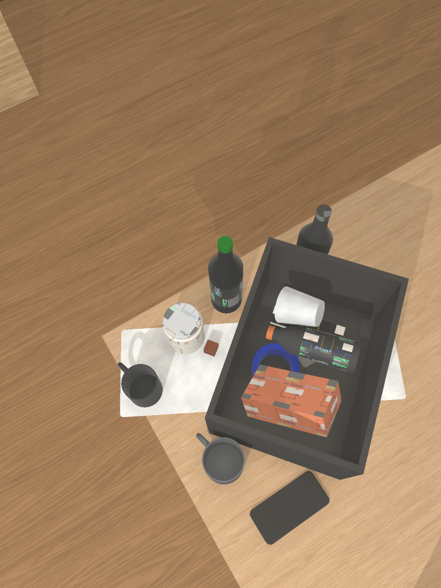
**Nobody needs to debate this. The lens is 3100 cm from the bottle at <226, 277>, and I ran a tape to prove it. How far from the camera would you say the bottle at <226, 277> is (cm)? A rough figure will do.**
I think there's been a mix-up: it looks like 110 cm, not 3100 cm.

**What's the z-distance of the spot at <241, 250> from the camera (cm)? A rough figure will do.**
215 cm.

